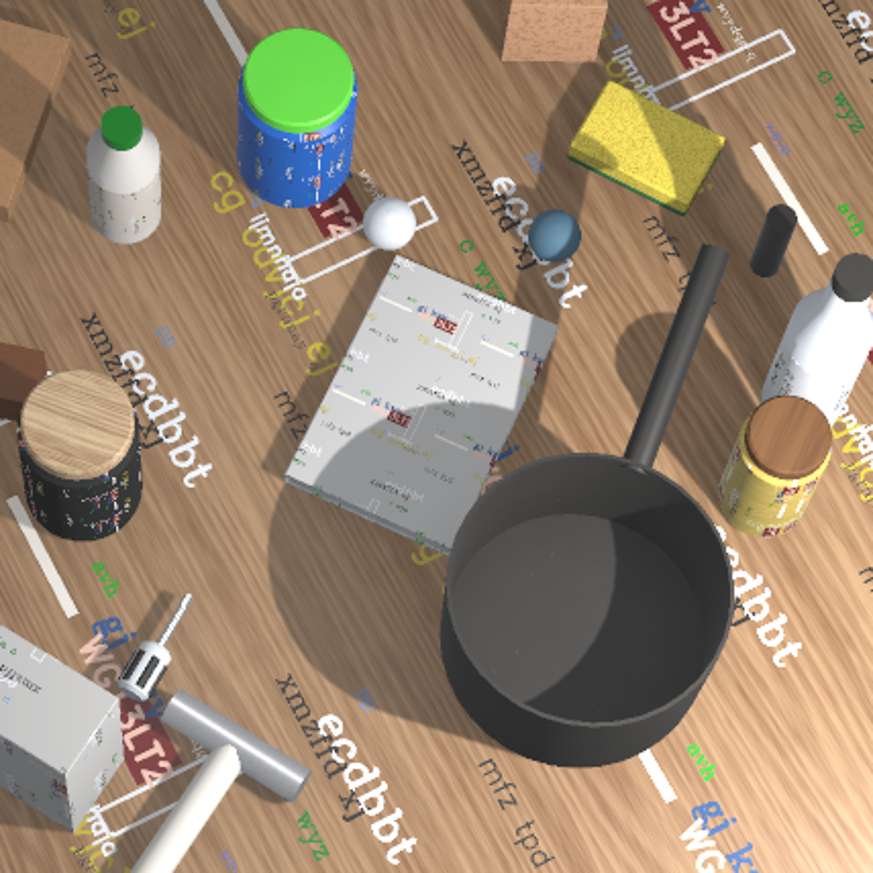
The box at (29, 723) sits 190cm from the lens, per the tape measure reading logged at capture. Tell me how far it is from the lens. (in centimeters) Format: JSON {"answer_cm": 190}
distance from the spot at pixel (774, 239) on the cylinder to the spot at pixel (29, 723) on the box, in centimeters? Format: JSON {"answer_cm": 57}
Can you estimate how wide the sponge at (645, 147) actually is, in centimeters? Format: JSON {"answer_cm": 6}
